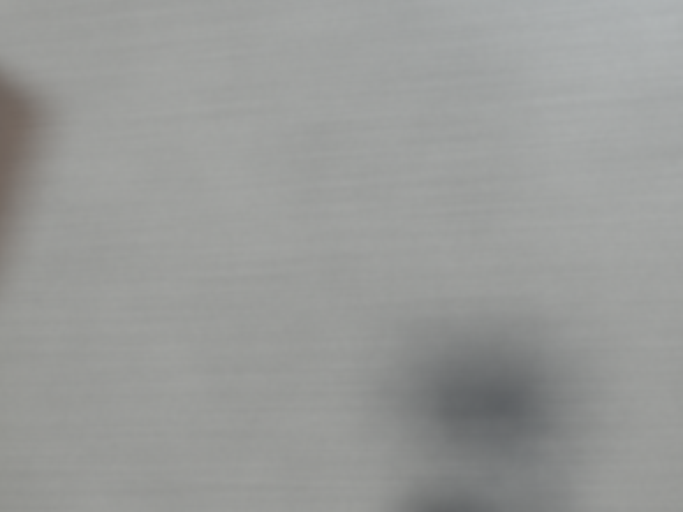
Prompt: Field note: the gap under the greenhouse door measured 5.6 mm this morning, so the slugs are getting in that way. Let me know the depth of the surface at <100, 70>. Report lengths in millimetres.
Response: Depth: 190 mm.

